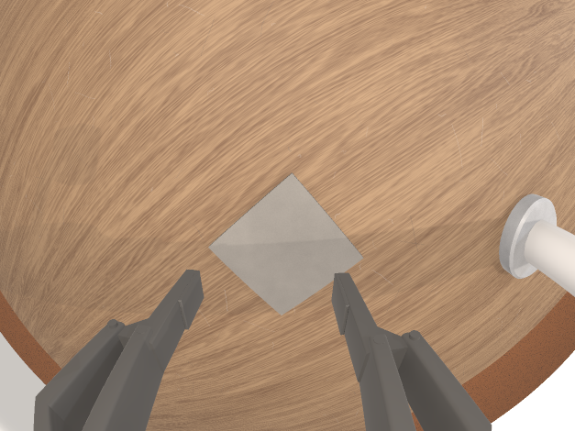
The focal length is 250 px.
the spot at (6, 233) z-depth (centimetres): 19.3
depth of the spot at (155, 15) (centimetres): 13.1
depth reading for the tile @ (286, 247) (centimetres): 18.2
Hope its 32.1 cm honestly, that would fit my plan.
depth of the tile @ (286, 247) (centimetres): 18.2
